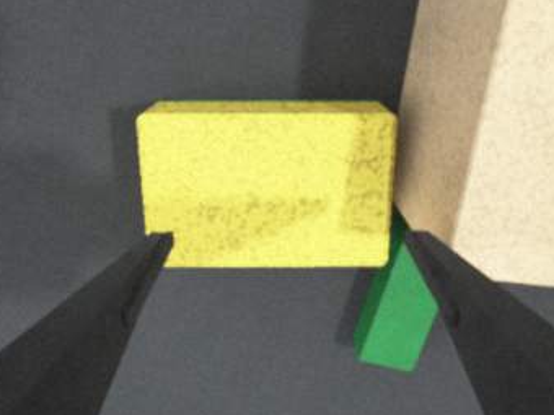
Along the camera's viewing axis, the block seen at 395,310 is 0.22 m out.
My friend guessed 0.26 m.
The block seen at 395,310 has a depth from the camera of 0.22 m.
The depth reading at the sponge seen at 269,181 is 0.18 m.
